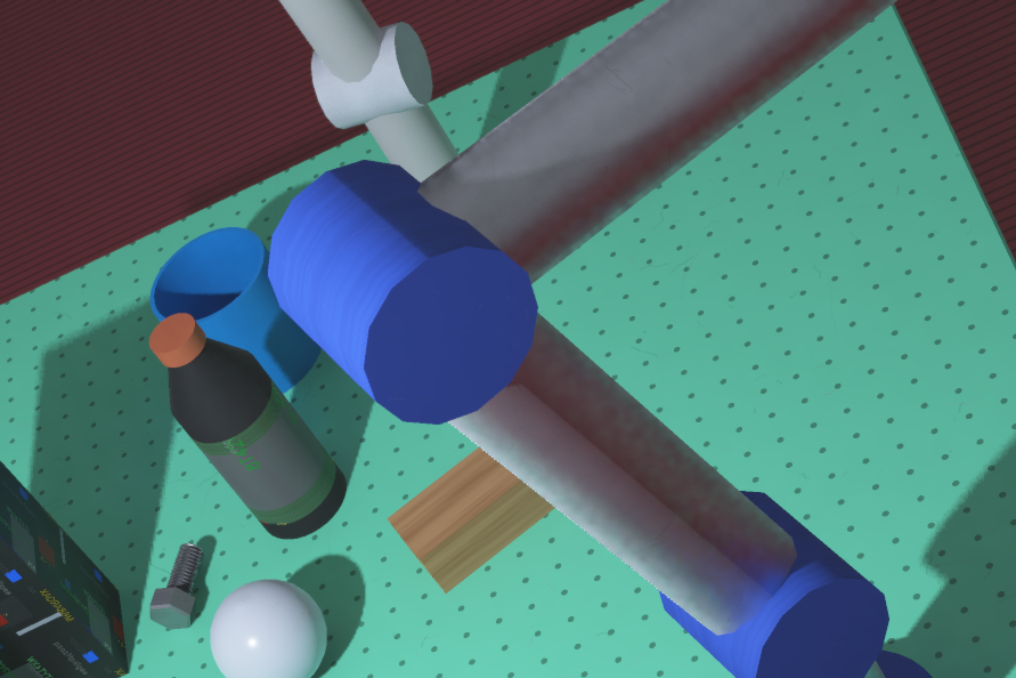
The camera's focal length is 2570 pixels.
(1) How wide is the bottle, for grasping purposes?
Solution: 0.06 m
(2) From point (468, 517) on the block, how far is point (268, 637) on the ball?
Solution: 0.13 m
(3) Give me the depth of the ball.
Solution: 1.45 m
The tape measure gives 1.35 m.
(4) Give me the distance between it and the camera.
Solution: 1.35 m
